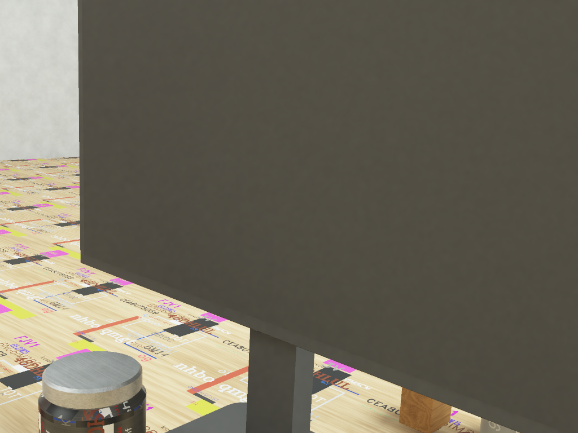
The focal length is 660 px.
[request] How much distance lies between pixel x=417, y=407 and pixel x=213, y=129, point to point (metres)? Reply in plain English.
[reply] About 0.358m, straight-line.
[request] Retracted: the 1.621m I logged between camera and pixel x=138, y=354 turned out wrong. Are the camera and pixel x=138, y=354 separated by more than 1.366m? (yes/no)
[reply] No
